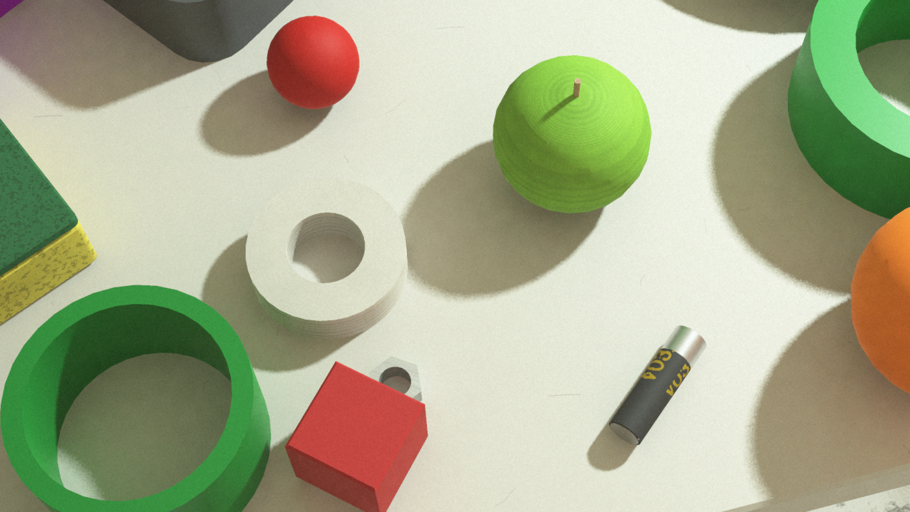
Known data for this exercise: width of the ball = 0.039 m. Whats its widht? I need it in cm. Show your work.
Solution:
Actual size ≈ 3.9 cm (given)
So the width is 3.9 cm.
